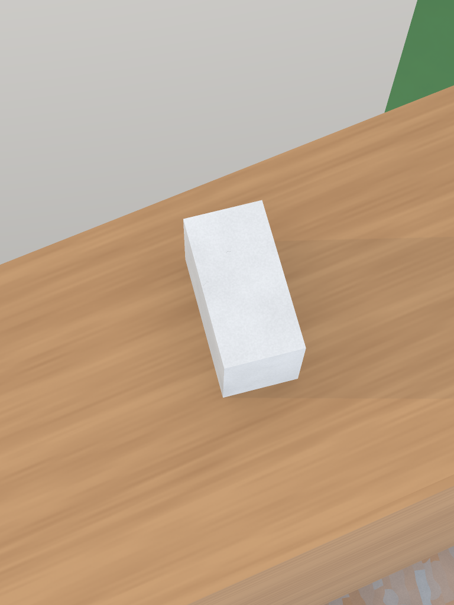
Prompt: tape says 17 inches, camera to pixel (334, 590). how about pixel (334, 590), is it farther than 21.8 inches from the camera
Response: No.

